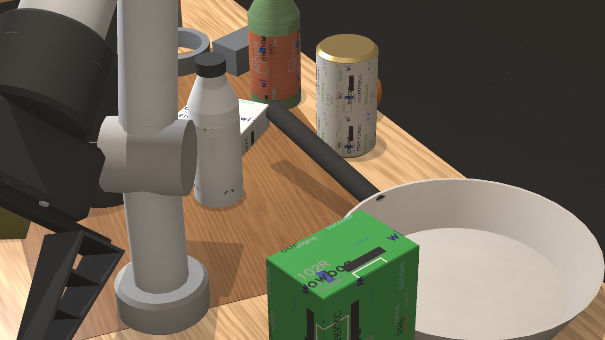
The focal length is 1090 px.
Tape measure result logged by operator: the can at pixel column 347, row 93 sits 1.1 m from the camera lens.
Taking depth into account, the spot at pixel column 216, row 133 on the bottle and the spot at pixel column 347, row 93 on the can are 0.15 m apart.
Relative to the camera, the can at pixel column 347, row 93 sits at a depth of 1.1 m.
